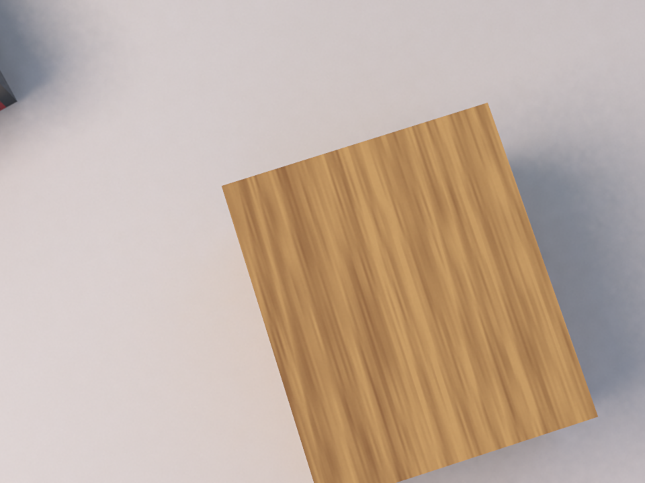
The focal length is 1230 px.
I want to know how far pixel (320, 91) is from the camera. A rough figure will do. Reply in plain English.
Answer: The depth is 0.27 m.
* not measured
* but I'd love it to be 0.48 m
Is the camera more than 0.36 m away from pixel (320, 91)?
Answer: no
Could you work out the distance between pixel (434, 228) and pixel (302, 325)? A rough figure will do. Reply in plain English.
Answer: Straight line: 0.03 m.
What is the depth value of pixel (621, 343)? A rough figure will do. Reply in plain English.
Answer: Depth: 0.26 m.
